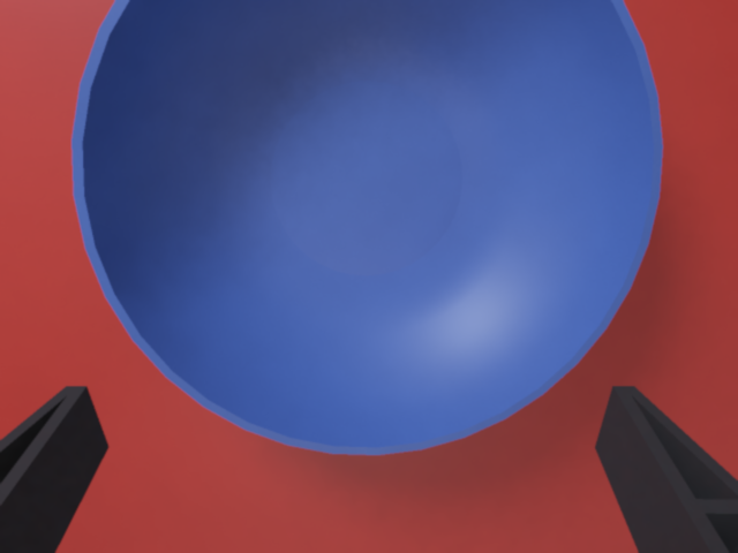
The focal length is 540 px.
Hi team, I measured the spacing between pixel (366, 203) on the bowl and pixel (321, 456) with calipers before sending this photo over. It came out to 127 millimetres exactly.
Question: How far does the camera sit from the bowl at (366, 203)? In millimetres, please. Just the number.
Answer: 232

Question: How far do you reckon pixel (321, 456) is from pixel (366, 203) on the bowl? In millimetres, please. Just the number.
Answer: 127

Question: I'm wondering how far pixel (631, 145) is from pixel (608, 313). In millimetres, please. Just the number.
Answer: 62

